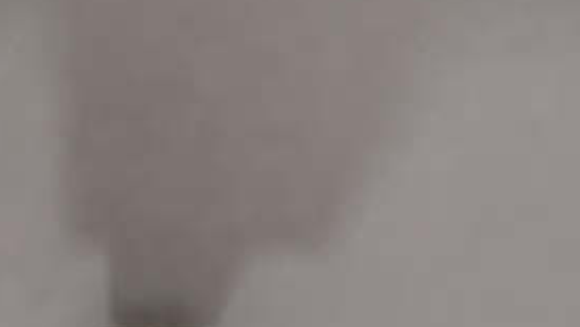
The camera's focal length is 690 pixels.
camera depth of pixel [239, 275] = 13 cm
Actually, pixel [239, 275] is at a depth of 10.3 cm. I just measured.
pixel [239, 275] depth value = 10.3 cm
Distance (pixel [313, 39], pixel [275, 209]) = 2.6 cm
